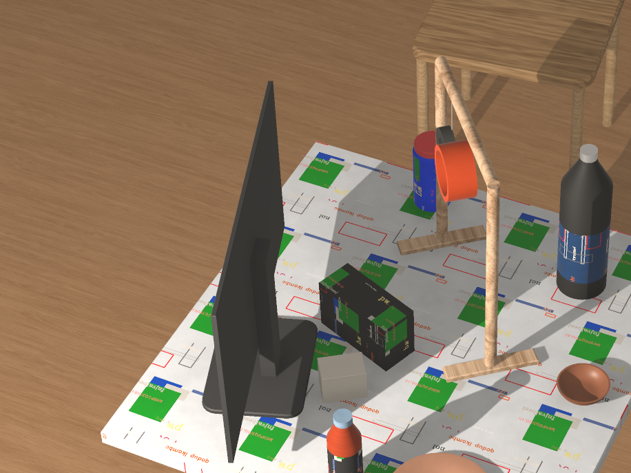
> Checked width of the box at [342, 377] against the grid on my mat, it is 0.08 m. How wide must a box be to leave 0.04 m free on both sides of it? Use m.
0.16 m
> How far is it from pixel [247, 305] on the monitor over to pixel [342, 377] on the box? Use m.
0.22 m
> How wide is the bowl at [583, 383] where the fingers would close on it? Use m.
0.09 m
